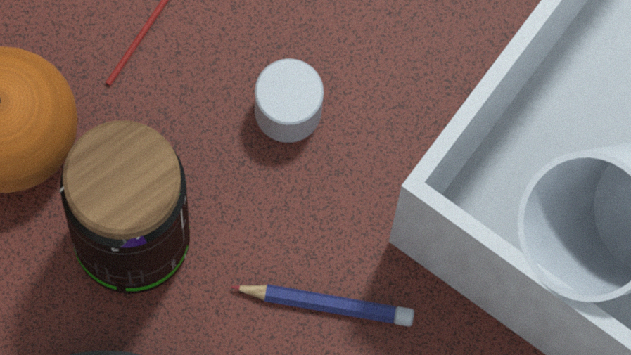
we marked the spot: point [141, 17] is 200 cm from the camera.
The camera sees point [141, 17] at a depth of 200 cm.
